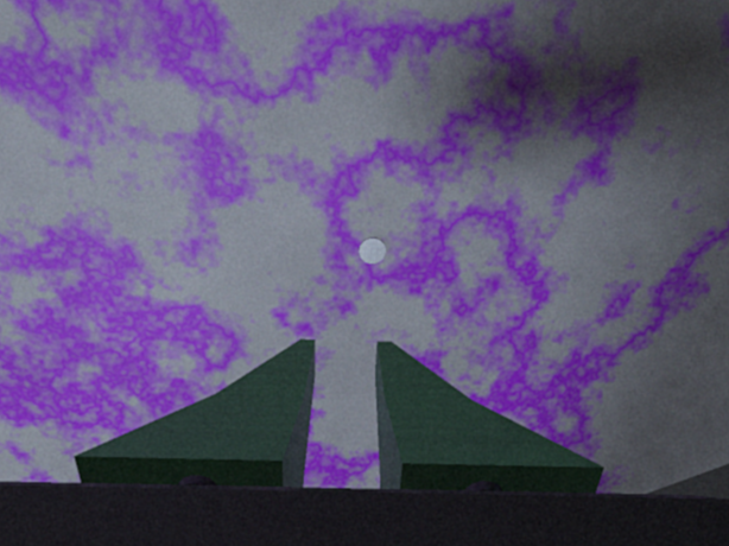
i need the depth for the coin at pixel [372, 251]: Roughly 32.9 centimeters from the viewpoint.
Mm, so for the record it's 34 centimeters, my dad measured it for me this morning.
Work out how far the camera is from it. 34 centimeters, as you mentioned.
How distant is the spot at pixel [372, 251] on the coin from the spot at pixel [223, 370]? 15.8 centimeters
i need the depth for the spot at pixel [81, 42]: 27.7 centimeters.
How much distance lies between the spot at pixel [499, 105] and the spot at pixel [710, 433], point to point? Straight line: 37.9 centimeters.
